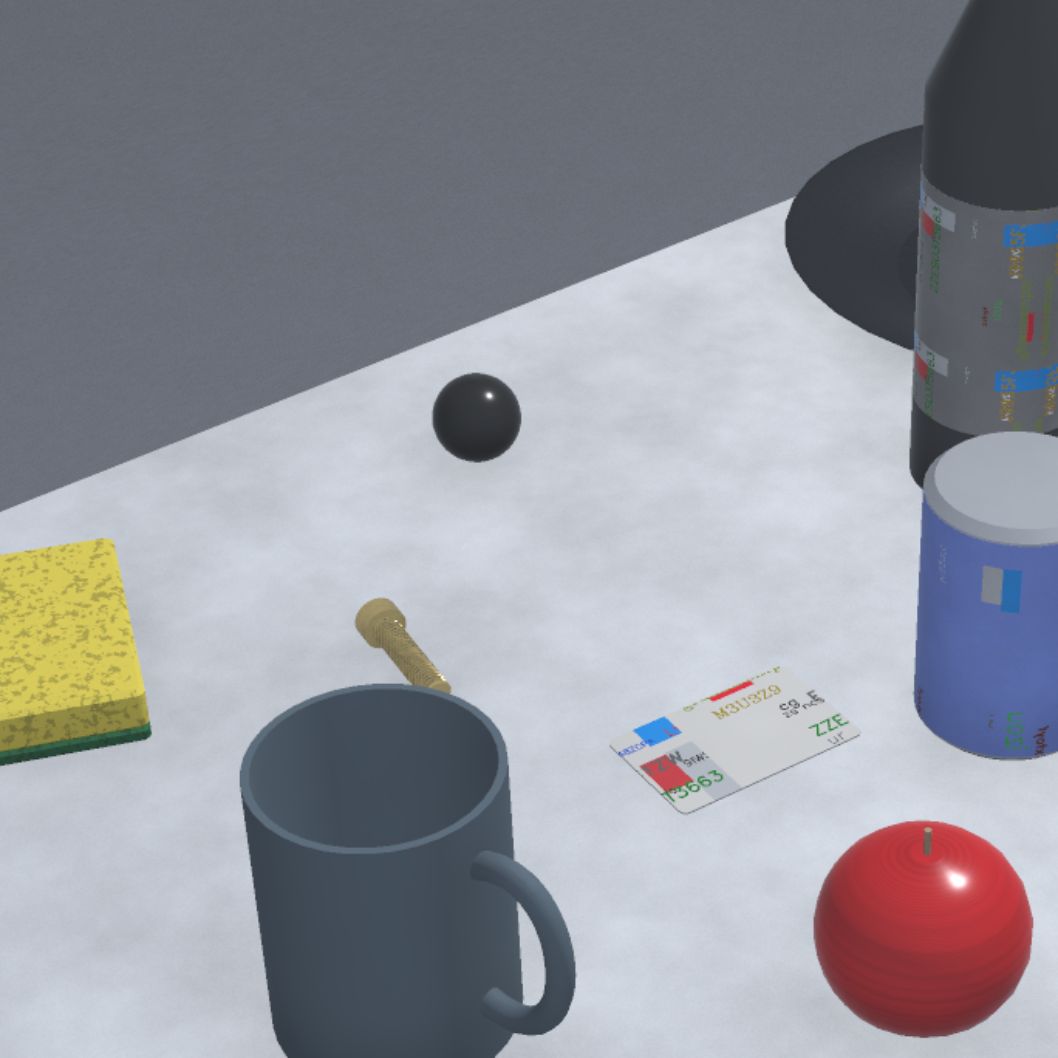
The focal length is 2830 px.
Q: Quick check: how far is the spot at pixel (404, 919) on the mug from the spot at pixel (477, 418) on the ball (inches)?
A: 14.9 inches
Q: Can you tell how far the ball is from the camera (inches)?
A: 49.1 inches
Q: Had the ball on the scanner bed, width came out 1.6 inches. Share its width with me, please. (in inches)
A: 1.6 inches
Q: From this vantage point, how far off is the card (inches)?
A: 46.4 inches
